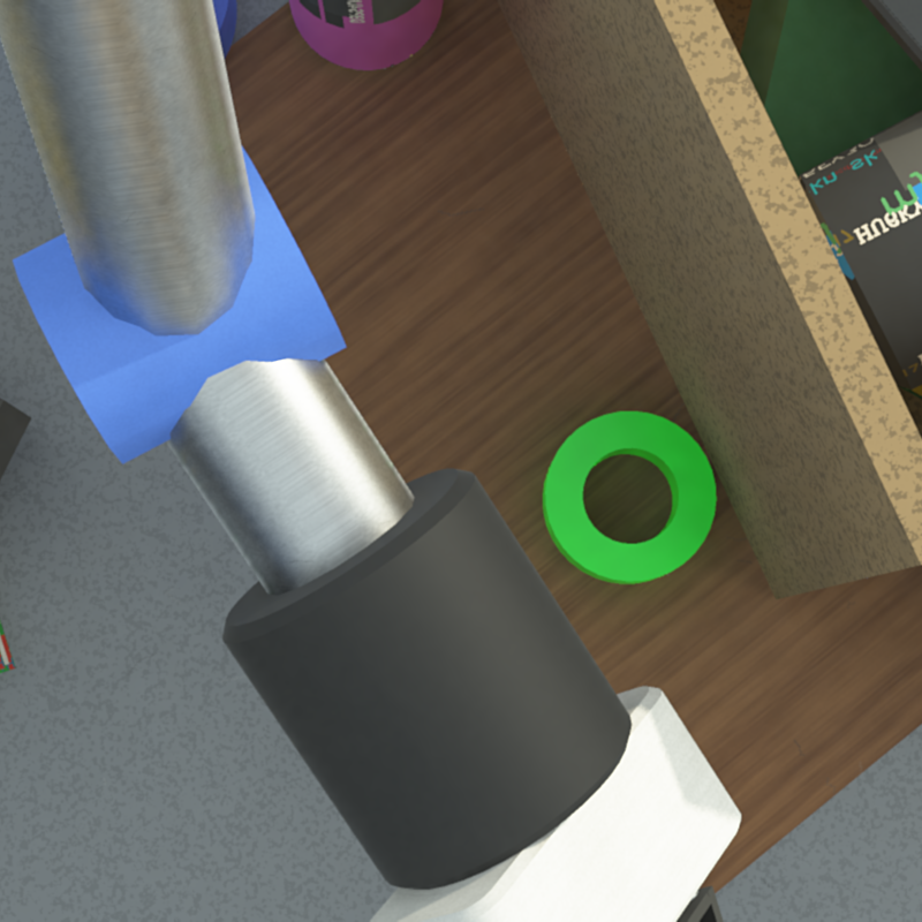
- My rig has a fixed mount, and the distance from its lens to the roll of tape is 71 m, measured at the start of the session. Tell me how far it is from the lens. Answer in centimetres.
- Roughly 71 cm. The 71 m figure must have the wrong number or unit.
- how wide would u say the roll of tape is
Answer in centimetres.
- Something like 6 cm.
